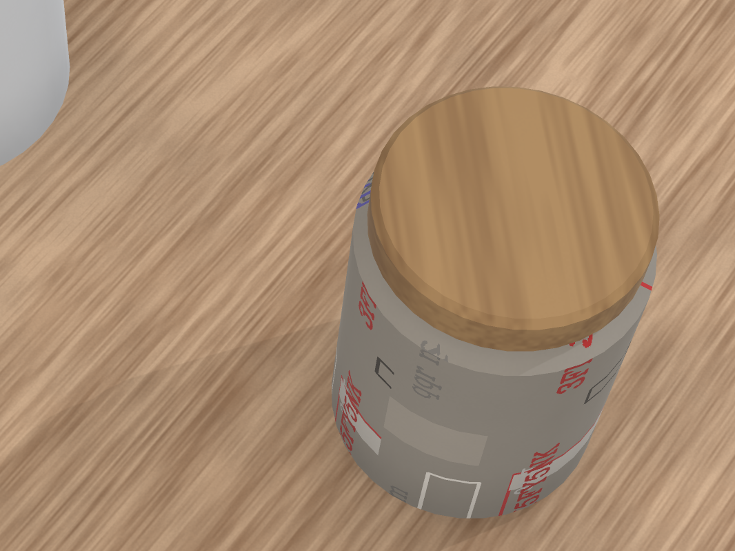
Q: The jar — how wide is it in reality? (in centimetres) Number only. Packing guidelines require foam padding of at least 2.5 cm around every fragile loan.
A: 7.8
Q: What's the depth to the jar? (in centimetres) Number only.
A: 45.5
